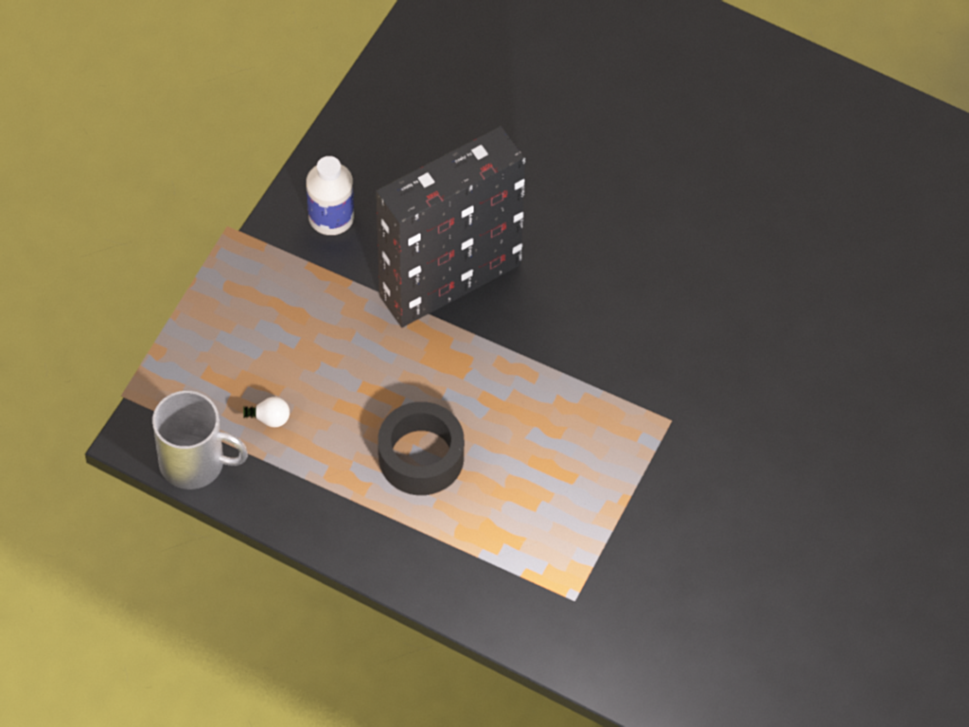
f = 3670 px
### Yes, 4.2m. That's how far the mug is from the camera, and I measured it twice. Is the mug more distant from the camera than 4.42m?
No.

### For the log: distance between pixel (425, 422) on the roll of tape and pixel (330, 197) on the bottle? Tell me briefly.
0.29m

